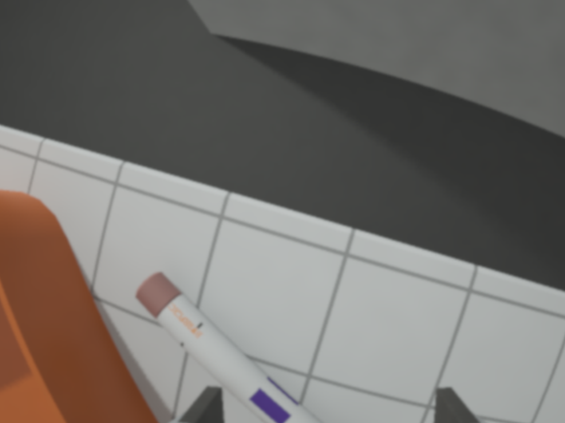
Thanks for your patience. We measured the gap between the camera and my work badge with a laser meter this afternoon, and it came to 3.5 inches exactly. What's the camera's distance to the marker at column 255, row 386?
approx. 5.5 inches
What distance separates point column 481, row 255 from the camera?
approx. 31.7 inches
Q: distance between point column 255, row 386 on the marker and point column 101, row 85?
approx. 39.7 inches
